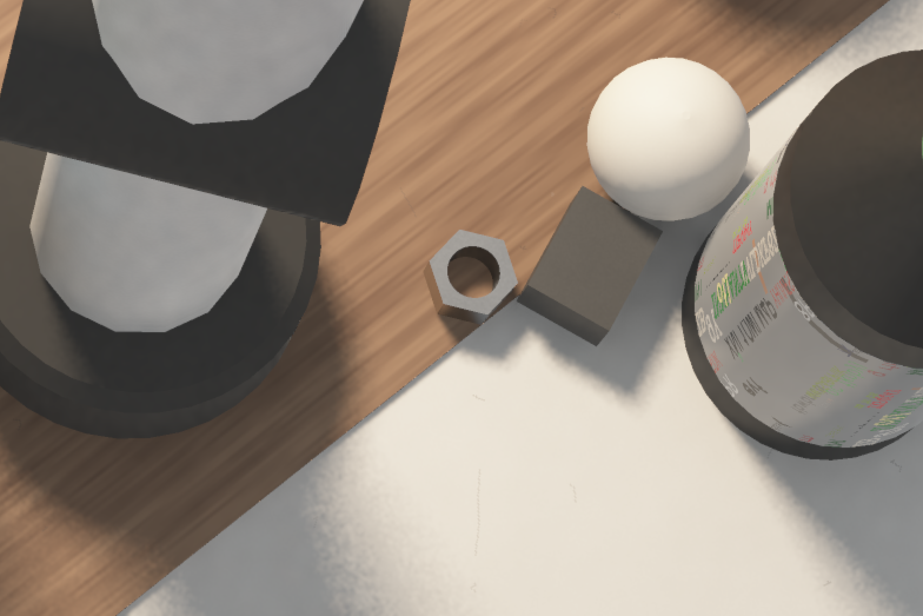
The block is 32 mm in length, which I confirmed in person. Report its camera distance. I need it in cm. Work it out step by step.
True size = 3.2 cm (from the question)
Endpoints: (558, 324), (621, 208)
Size in the image = √((621 - 558)² + (324 - 208)²) = 132 px
Focal length ≈ 4060 px
Distance = focal length · true size / size in the image = 4060 · 3.2 / 132 = 98.4 cm
